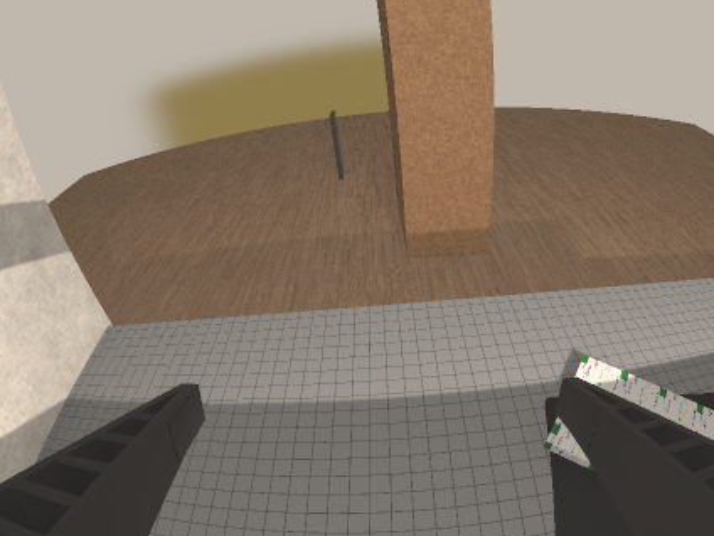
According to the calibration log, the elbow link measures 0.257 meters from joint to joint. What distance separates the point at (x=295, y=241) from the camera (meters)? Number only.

2.087

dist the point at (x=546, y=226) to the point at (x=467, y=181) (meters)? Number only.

0.667

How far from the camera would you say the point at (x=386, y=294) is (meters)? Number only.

1.634

